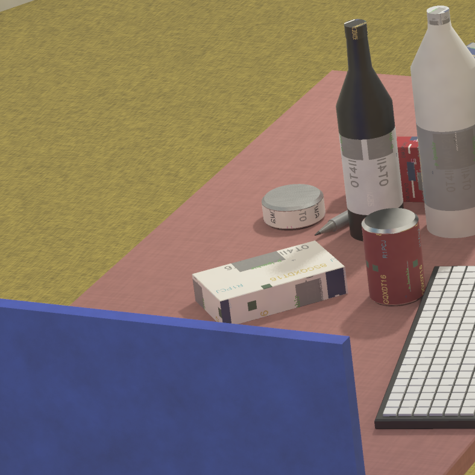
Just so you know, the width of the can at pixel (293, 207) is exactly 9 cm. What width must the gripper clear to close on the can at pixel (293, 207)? 9 cm
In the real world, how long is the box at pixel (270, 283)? 21 cm
